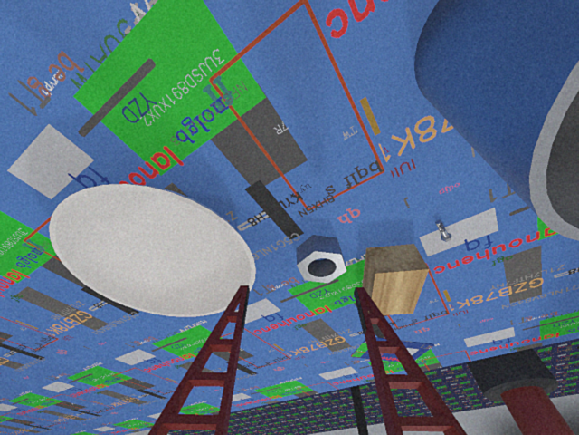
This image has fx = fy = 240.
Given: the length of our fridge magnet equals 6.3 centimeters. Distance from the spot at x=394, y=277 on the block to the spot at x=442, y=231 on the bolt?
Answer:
approx 4.7 centimeters
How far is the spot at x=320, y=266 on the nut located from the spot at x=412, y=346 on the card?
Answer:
About 19.5 centimeters apart.
